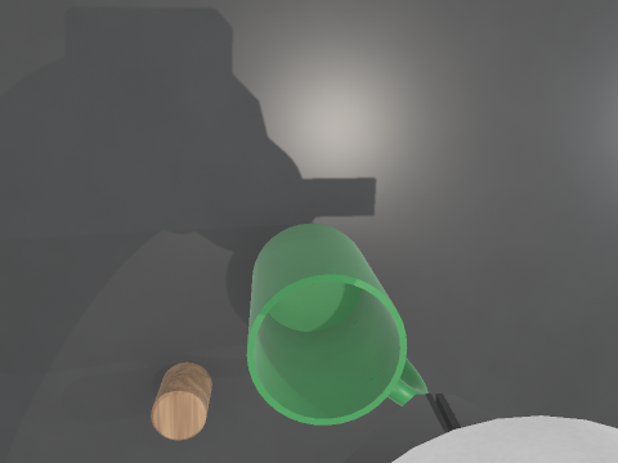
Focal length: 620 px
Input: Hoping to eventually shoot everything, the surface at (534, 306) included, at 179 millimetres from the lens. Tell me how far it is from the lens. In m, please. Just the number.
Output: 0.376
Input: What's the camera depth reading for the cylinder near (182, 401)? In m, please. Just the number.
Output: 0.331
